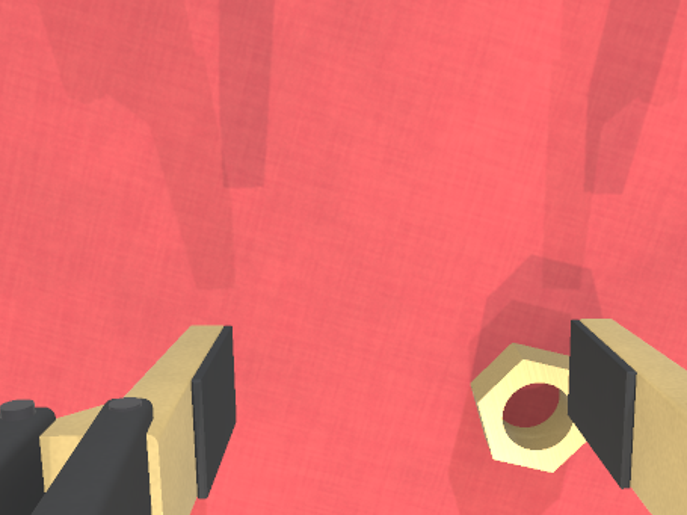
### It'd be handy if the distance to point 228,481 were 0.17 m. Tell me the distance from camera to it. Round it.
approx. 0.2 m

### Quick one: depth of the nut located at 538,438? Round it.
approx. 0.19 m

